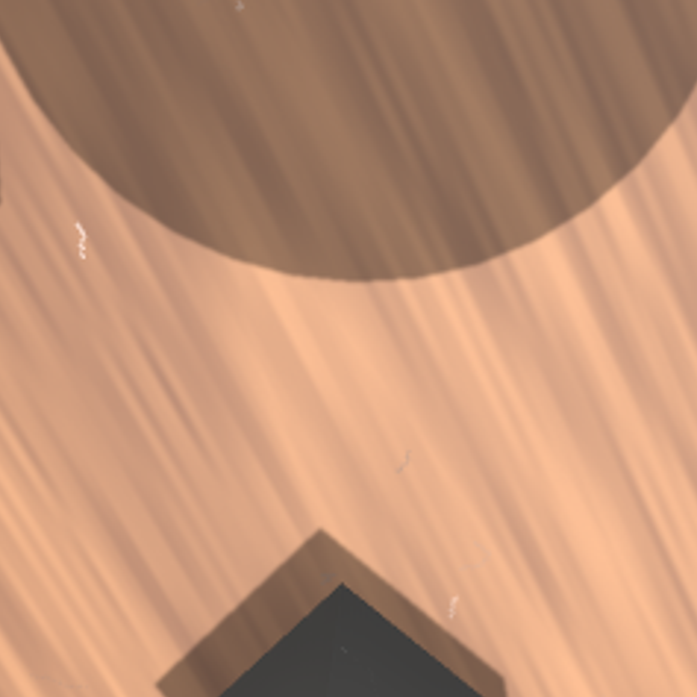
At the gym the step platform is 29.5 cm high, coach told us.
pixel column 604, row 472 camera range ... 18.2 cm
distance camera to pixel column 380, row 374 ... 17.8 cm
